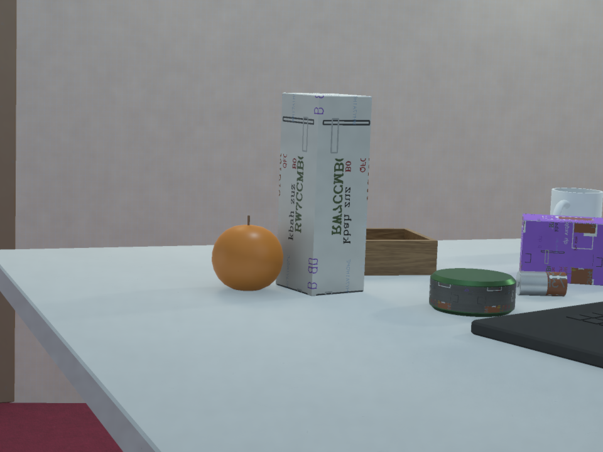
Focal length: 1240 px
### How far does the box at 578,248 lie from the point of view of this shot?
The range from the camera to the box at 578,248 is 140.3 cm.

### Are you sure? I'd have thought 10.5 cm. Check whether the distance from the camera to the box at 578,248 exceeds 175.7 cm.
no

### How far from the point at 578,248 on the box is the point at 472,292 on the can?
The distance from the point at 472,292 on the can to the point at 578,248 on the box is 25.9 cm.

